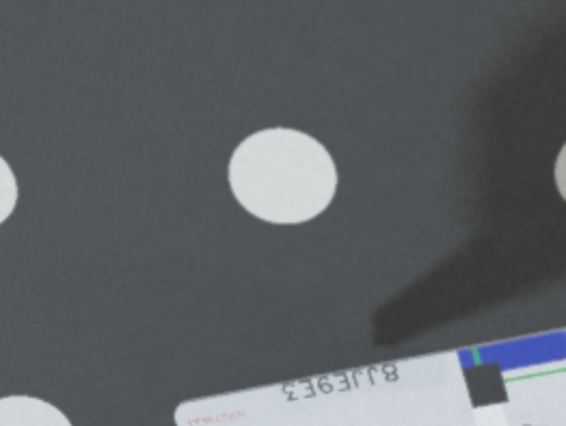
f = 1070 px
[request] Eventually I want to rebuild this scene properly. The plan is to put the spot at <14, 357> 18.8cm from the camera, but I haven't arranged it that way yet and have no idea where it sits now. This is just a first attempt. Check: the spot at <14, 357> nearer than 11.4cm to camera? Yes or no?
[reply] no
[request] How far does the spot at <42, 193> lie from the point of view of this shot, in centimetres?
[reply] 15.9cm
